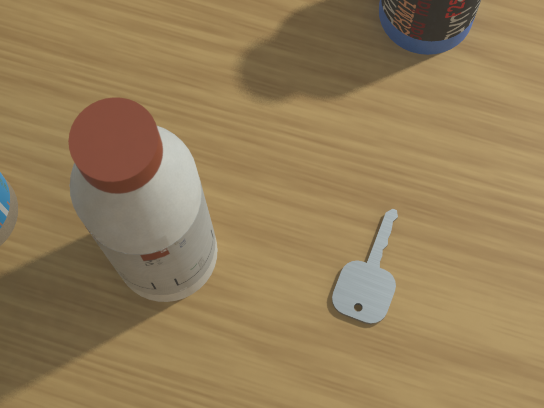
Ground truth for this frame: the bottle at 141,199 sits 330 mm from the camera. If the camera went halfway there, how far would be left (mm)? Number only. 165
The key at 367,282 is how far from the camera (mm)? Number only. 435
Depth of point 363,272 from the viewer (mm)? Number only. 437
